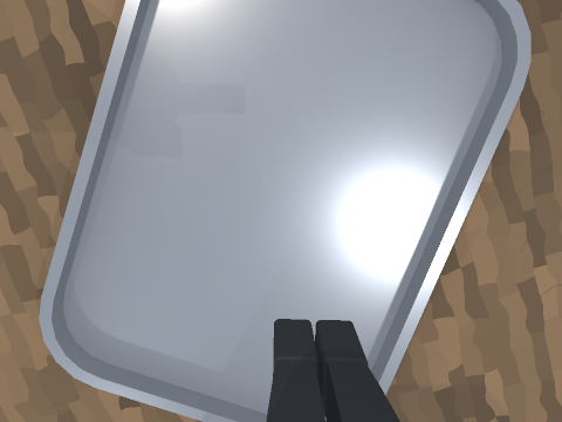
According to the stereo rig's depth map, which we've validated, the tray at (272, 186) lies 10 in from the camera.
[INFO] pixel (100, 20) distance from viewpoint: 9 in.
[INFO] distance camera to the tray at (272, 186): 10 in.
